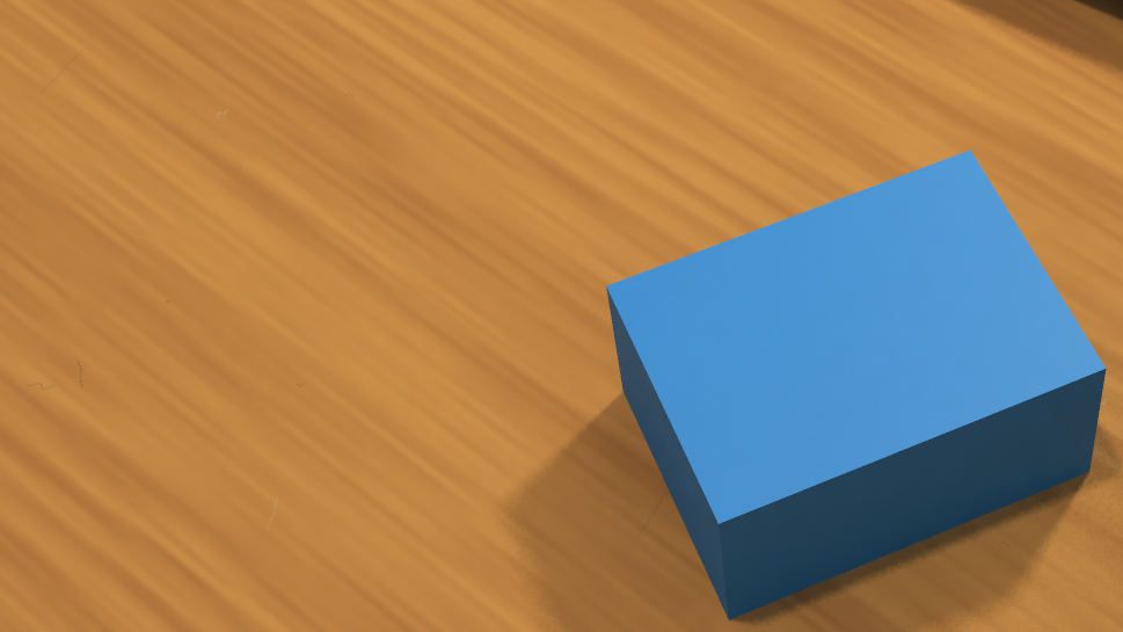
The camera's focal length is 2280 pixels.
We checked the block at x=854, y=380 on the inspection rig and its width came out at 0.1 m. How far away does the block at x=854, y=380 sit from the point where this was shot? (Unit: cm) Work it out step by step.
True span ~ 10.0 cm (given)
Edges: (654, 458), (1057, 292)
Span in pixels = sqrt((1057 - 654)**2 + (458 - 292)**2) = 436 px
Depth = focal length * true span / span in pixels = 2280 * 10.0 / 436 = 52.3 cm
